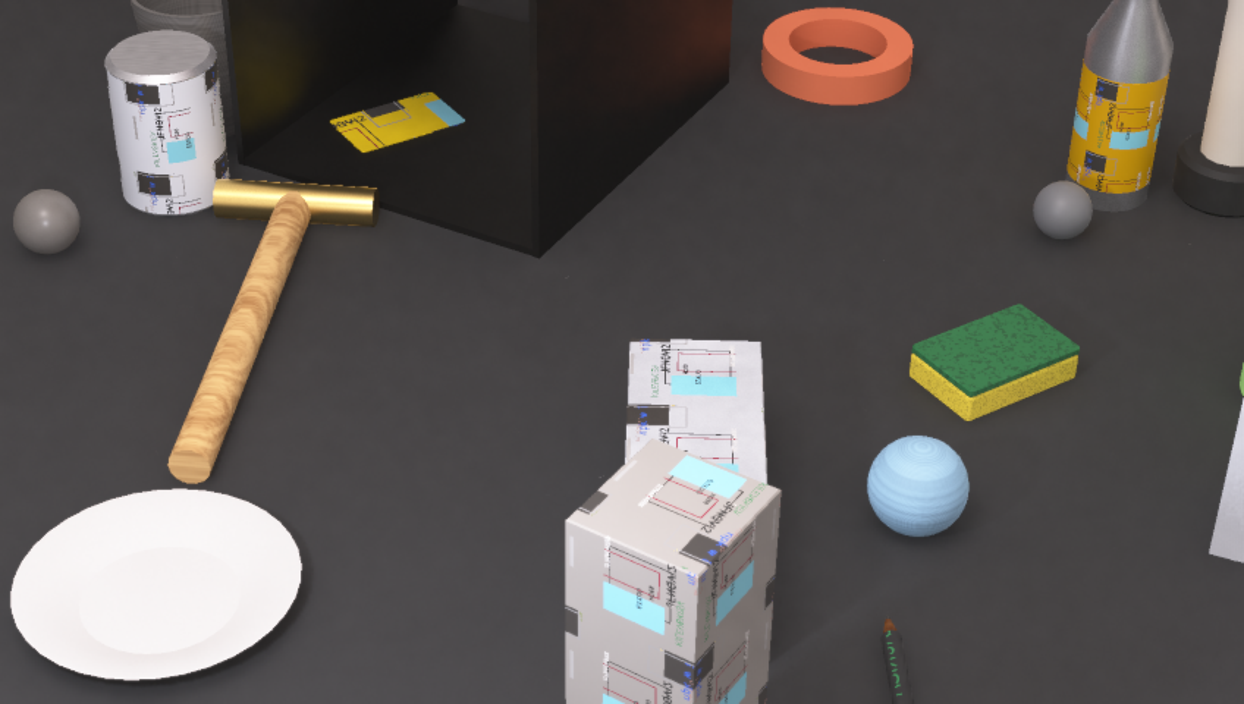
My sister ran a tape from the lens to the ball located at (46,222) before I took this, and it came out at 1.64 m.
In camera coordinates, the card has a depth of 1.83 m.
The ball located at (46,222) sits 1.64 m from the camera.
